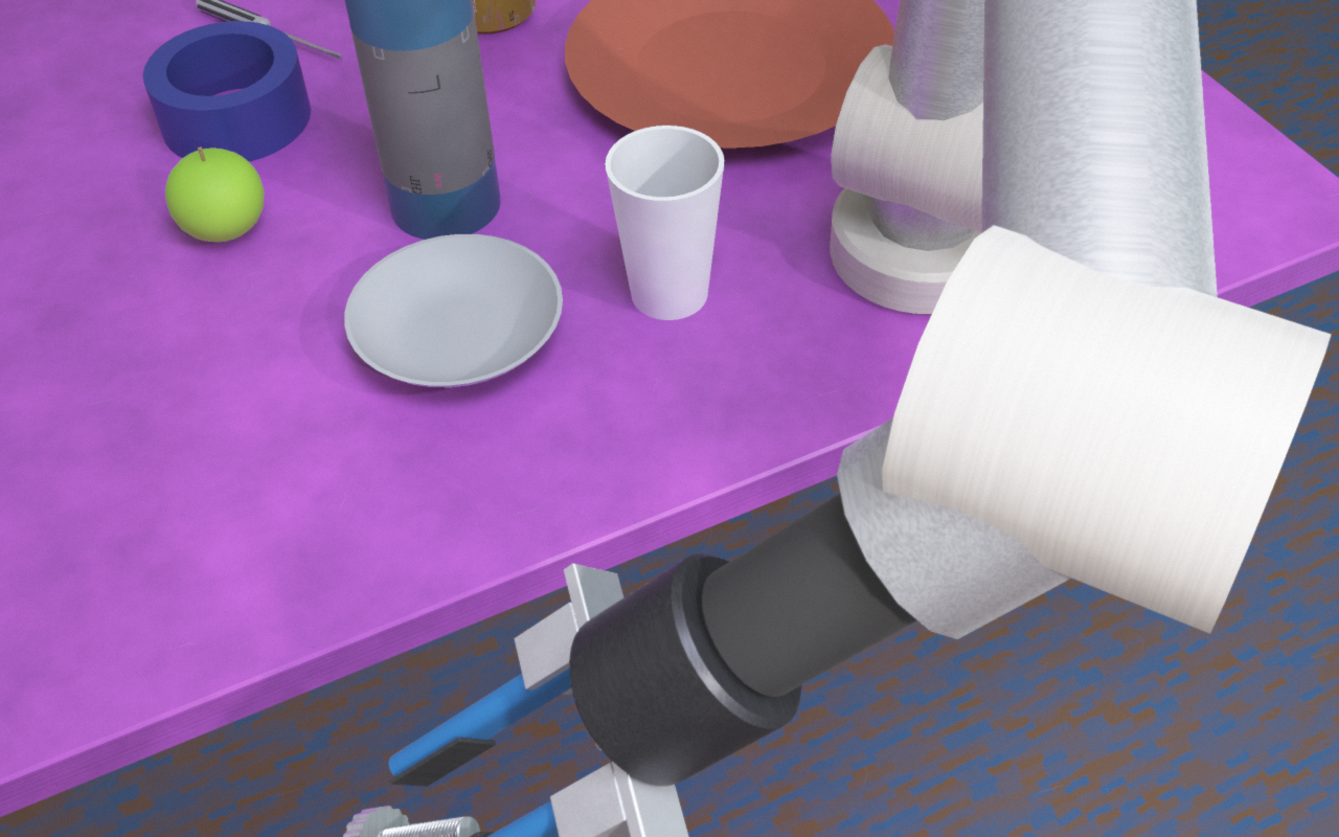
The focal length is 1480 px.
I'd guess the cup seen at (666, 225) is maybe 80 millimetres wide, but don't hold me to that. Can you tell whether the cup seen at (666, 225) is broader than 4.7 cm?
yep

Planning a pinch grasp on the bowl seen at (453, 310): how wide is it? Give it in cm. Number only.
13.4

